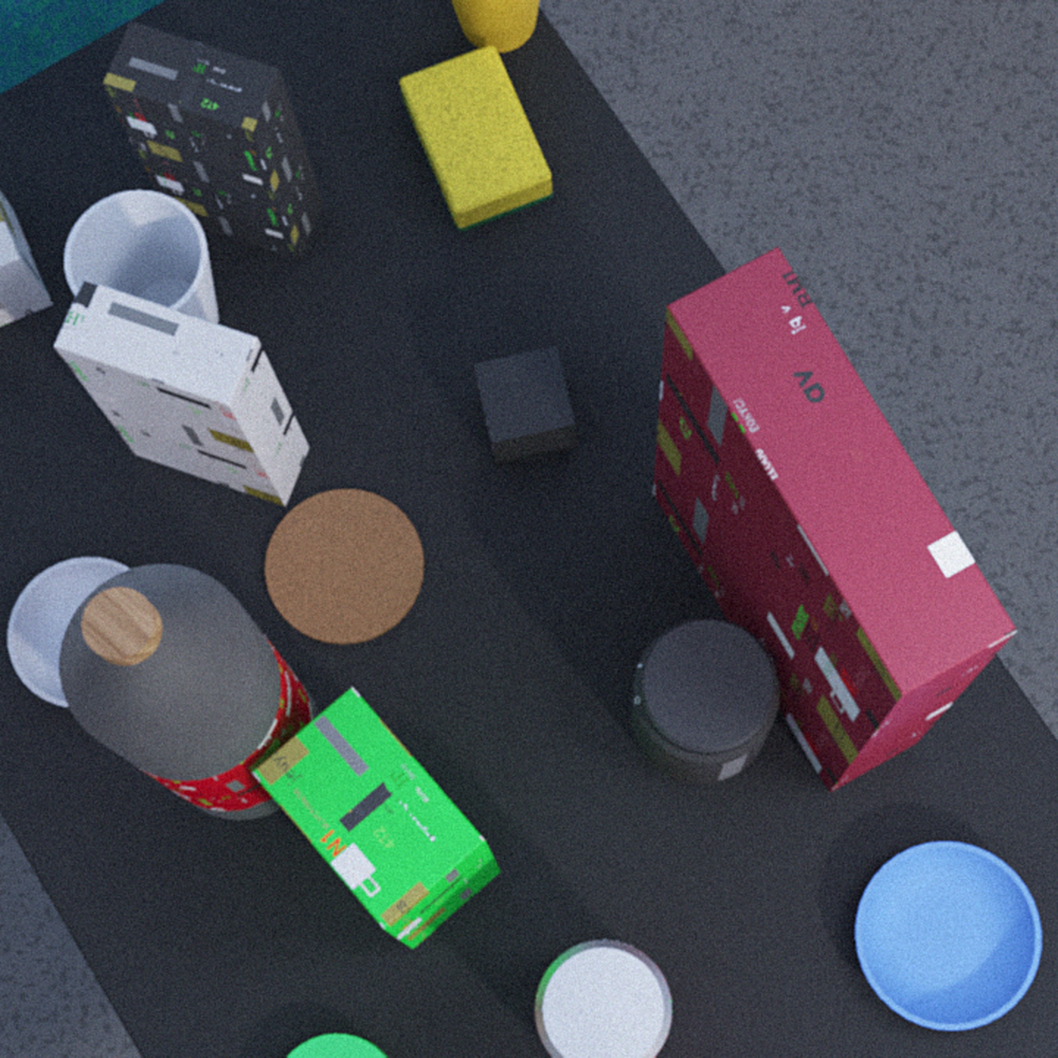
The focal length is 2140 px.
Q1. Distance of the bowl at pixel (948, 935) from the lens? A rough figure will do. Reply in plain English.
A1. The bowl at pixel (948, 935) sits about 115 cm away.

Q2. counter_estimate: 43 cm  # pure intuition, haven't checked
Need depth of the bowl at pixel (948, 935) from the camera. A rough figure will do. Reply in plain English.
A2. The depth is 115 cm.

